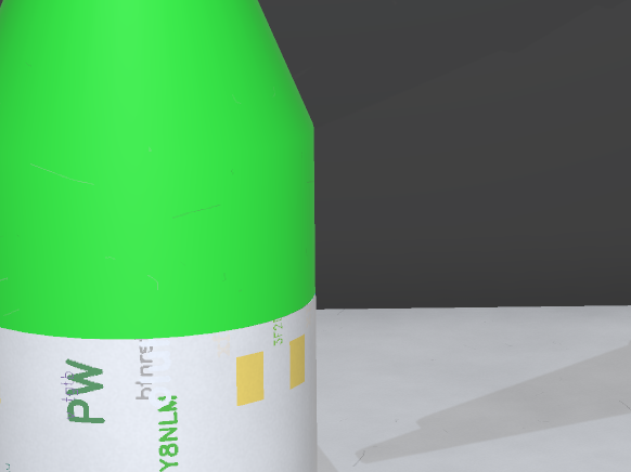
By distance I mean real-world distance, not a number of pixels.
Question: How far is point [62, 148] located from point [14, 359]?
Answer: roughly 4.6 centimetres

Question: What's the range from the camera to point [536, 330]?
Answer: roughly 101.6 centimetres

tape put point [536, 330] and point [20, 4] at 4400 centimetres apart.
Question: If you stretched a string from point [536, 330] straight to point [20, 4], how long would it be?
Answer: 4400 centimetres can't be right. It looks like about 60.1 centimetres.

